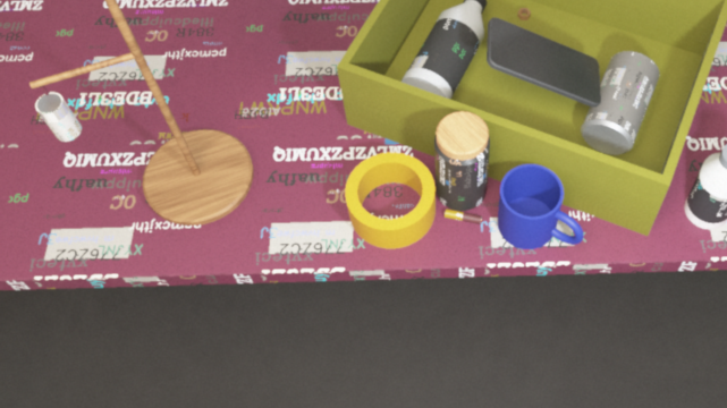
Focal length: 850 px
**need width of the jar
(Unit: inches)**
The span of the jar from edge to edge is 2.3 in.

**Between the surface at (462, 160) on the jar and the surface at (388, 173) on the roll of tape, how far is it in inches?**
The direct distance between the surface at (388, 173) on the roll of tape and the surface at (462, 160) on the jar works out to 5.3 in.

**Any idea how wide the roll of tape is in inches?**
Edge to edge, the roll of tape spans 4 in.

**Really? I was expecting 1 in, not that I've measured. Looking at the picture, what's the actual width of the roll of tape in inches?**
The roll of tape has a width of 4 in.

